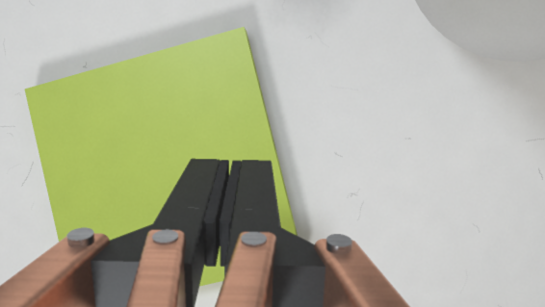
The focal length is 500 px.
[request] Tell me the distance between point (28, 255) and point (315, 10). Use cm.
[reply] The distance is about 13.8 centimetres.
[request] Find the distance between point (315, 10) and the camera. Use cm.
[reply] That's 17.4 centimetres.
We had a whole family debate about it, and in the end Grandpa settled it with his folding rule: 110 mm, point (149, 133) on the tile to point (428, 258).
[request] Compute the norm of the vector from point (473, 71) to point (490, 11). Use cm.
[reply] I get 4 centimetres.
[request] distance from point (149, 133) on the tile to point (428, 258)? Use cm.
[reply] 11 centimetres
